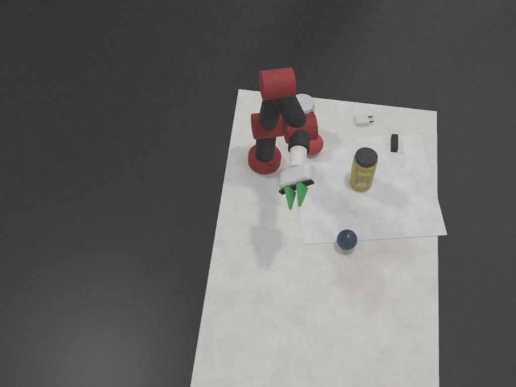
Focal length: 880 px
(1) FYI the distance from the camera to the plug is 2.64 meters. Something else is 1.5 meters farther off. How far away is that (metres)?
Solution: 4.14
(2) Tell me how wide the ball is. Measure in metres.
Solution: 0.06
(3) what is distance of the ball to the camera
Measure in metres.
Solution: 2.35
